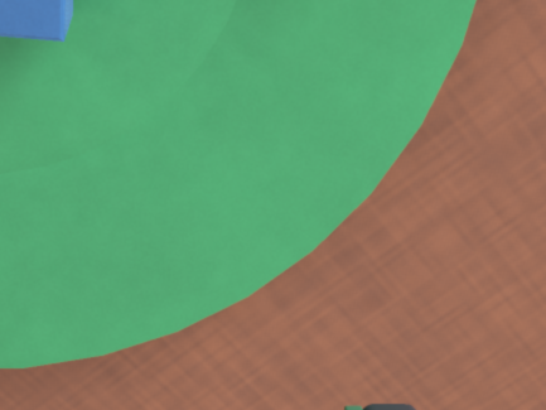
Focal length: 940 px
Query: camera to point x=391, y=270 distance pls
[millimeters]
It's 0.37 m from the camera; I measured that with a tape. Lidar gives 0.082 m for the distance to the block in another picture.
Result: 370mm
